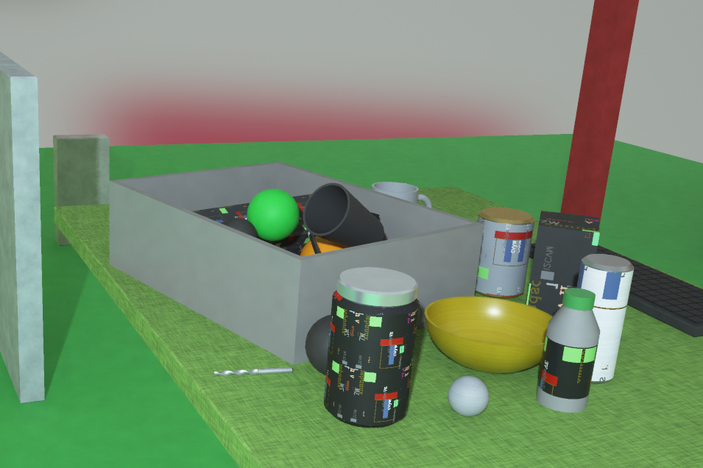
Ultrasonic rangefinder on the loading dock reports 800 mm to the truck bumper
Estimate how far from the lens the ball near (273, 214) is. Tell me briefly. Measured from the camera, the ball near (273, 214) is 1157 mm away.
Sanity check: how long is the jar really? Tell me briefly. The longest visible dimension of the jar is 151 mm.
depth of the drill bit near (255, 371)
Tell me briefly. The distance between the lens and the drill bit near (255, 371) is 990 mm.
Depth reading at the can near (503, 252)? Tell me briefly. Relative to the camera, the can near (503, 252) sits at a depth of 1239 mm.
